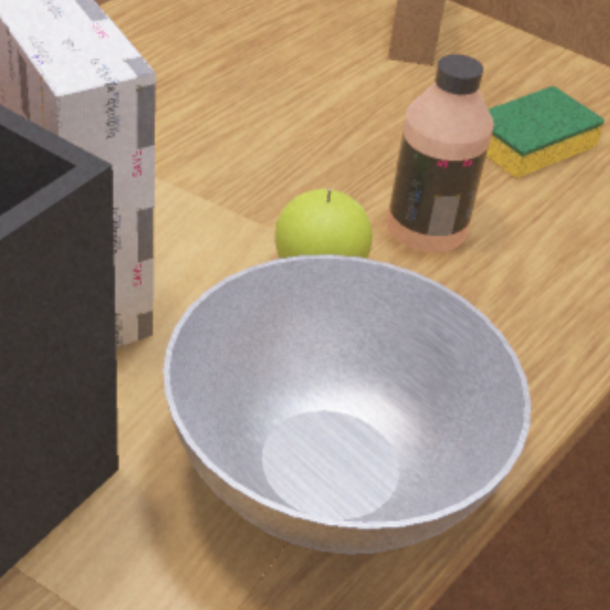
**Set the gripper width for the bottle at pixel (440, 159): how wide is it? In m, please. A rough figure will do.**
I'd put it at 0.06 metres.

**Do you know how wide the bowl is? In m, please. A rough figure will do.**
Maybe 0.19 metres.

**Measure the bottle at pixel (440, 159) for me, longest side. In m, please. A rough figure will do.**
It comes to about 0.14 metres.

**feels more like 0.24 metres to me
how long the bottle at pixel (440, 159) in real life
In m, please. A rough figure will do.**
It measures roughly 0.14 metres.

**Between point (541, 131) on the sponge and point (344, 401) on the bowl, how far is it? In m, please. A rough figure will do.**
They're about 0.32 metres apart.

